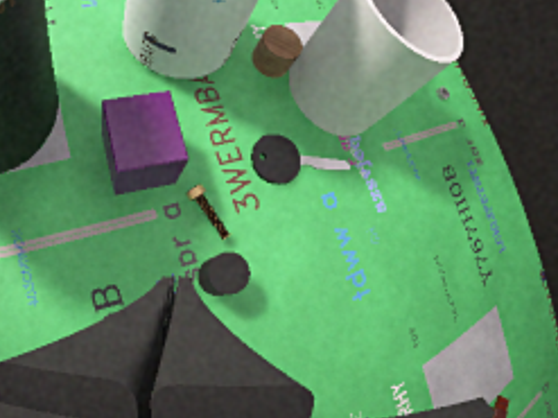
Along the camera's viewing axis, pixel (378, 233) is 23.5 centimeters out.
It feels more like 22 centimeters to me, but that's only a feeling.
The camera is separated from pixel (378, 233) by 23.5 centimeters.
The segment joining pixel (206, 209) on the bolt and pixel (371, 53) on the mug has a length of 10.7 centimeters.
